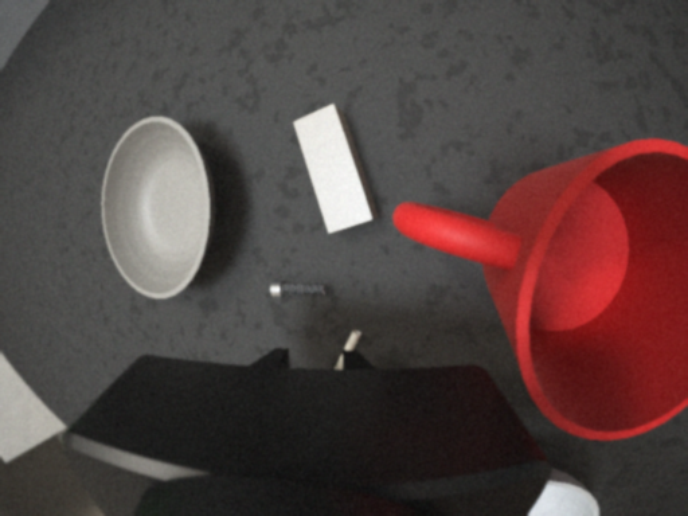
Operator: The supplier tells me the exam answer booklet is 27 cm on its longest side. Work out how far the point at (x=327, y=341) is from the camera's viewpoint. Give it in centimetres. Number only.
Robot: 17.5
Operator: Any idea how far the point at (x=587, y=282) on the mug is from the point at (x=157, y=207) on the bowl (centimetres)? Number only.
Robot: 25.7
